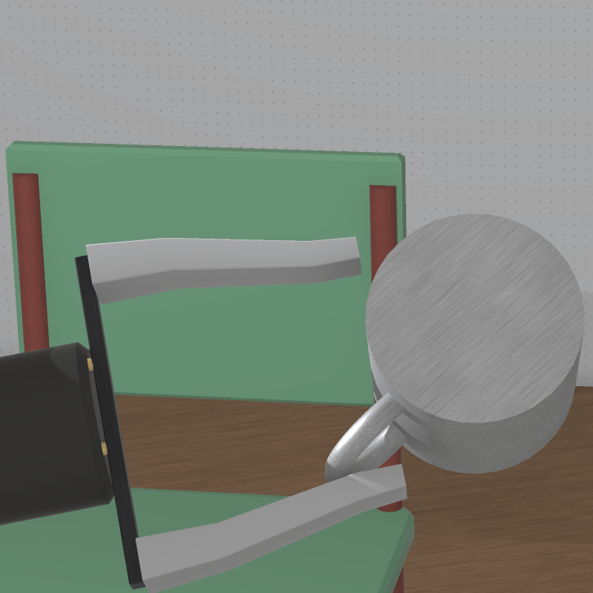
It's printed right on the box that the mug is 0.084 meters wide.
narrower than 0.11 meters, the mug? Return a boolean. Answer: True
